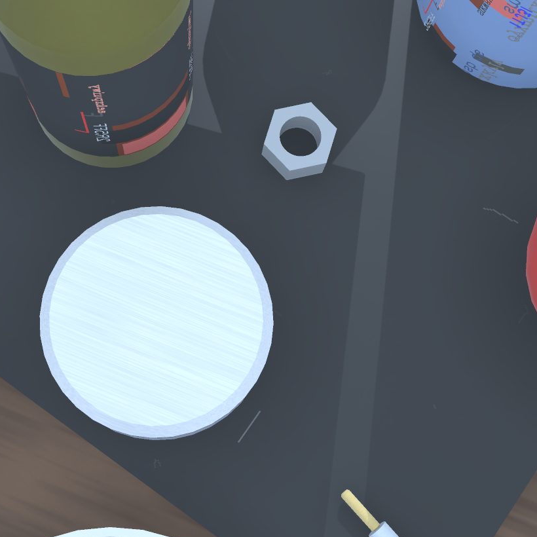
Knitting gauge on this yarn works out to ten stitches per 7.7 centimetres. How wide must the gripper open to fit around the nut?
About 2.5 centimetres
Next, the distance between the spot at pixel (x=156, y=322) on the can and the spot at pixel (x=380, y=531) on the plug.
About 11.4 centimetres
